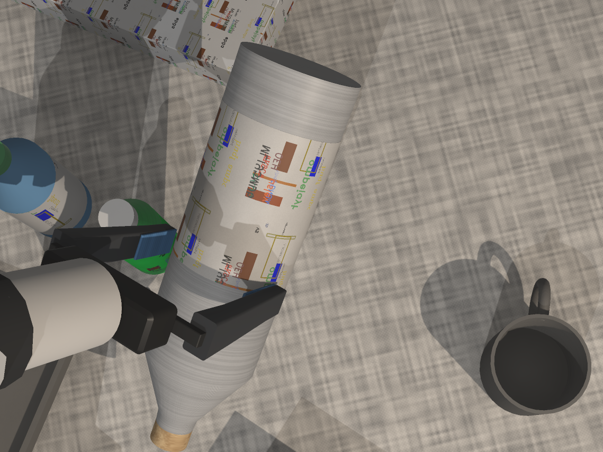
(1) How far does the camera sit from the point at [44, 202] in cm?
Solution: 76.1 centimetres
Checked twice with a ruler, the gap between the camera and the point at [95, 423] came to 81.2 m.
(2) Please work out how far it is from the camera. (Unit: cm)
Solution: About 81.2 centimetres, going by the photo. Is 81.2 m a typo?
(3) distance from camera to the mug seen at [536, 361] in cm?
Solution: 78.6 centimetres
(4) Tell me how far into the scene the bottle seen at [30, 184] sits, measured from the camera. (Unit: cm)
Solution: 73.6 centimetres
